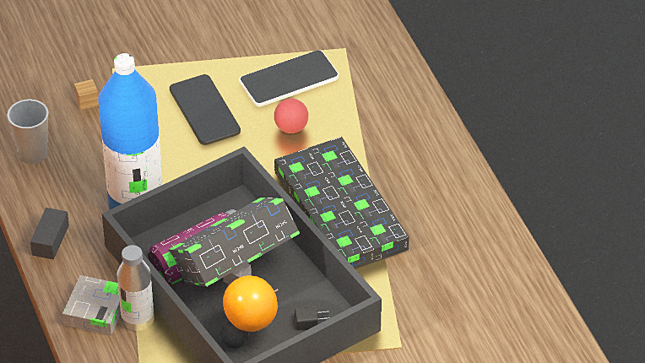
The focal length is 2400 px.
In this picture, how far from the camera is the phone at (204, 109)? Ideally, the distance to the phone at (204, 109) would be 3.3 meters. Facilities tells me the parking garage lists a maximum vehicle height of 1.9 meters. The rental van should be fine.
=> 3.93 meters
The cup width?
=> 0.06 meters
